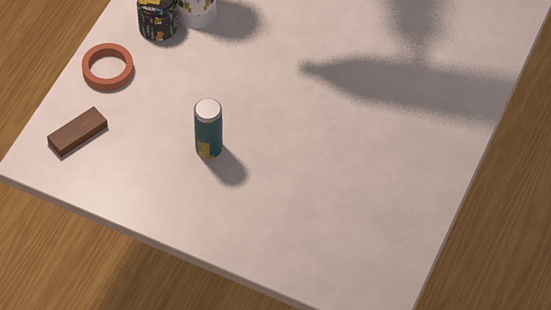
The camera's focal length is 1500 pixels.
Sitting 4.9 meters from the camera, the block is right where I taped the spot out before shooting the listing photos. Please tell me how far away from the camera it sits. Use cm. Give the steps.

Distance from the camera = 490.0 cm (given)
So the depth is 490.0 cm.
